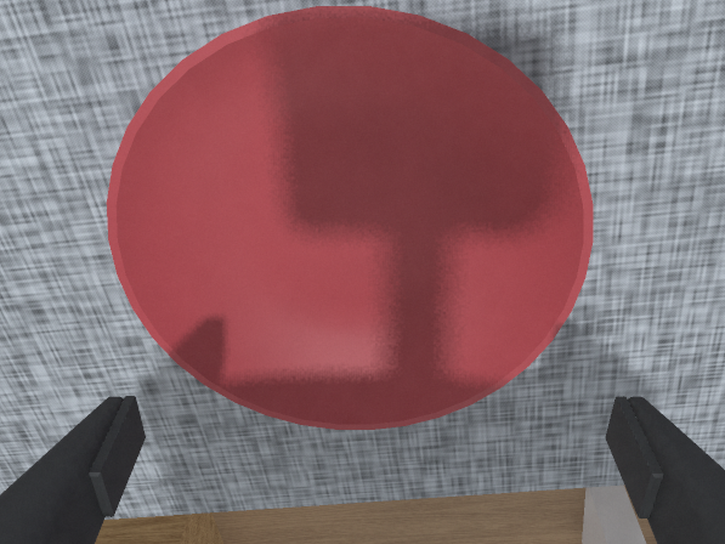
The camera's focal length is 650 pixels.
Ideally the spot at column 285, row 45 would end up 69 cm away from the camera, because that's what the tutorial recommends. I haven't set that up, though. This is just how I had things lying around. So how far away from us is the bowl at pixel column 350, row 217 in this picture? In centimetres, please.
approx. 23.4 centimeters
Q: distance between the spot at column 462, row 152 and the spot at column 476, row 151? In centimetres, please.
approx. 0.5 centimeters
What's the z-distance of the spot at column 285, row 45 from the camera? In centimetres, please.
approx. 18.6 centimeters
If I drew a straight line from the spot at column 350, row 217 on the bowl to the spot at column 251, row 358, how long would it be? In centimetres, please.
approx. 6.8 centimeters
